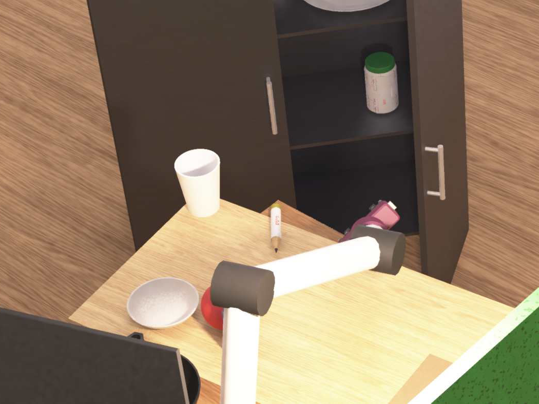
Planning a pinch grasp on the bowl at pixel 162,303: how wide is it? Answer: About 0.12 m
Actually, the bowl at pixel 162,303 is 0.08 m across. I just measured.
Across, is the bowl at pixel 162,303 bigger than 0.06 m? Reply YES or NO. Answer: YES
